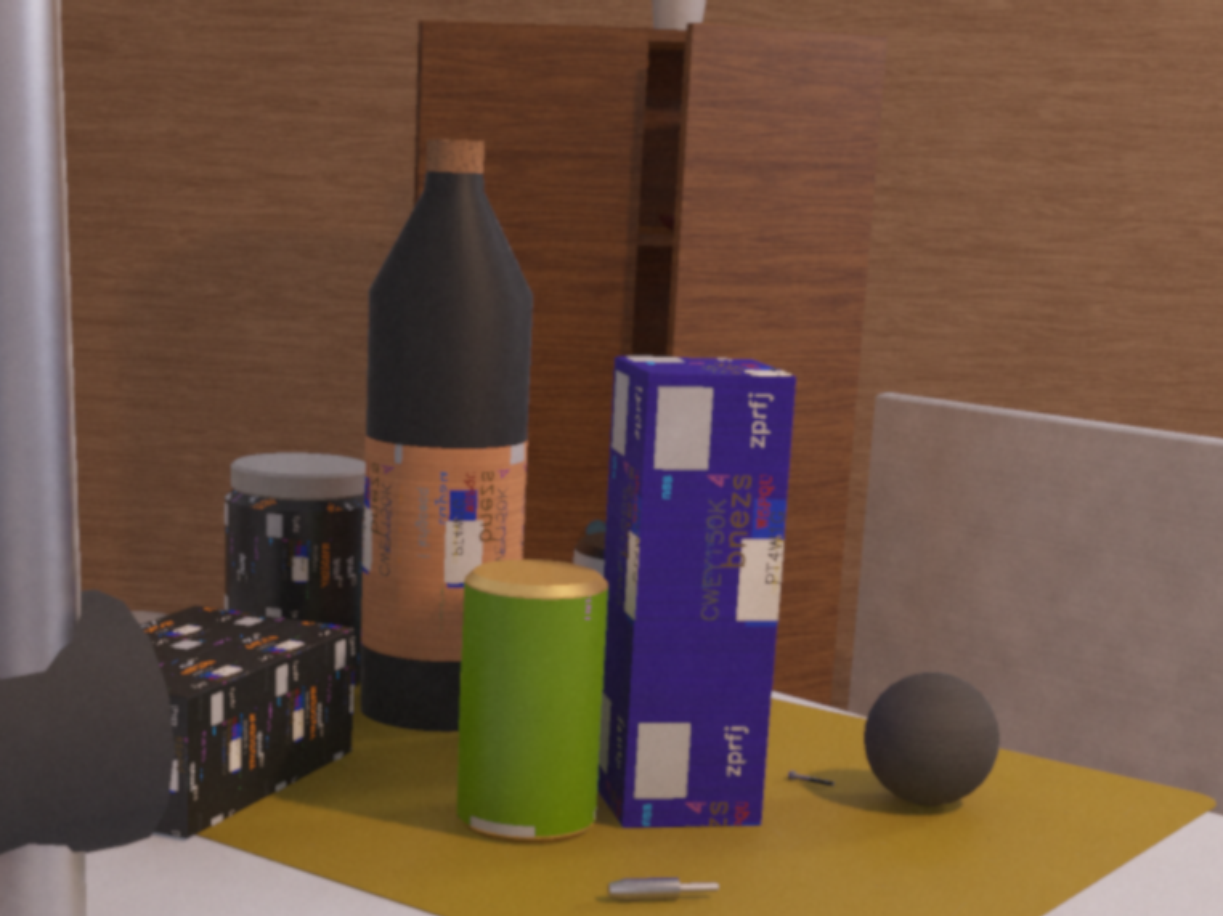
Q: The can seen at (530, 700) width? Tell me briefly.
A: Width-wise, the can seen at (530, 700) comes in at 6.4cm.
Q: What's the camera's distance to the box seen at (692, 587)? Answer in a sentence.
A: In camera coordinates, the box seen at (692, 587) has a depth of 94.6cm.
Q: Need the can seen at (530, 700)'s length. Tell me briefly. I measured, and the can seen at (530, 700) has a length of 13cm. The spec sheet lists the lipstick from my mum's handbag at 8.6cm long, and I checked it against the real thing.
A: Along its longest axis, the can seen at (530, 700) measures 13cm.
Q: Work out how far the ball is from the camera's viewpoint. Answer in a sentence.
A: Seen from the camera, the ball lies at a depth of 99.2cm.
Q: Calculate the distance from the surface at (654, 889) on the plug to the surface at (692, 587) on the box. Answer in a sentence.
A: The surface at (654, 889) on the plug and the surface at (692, 587) on the box are 15.2cm apart.
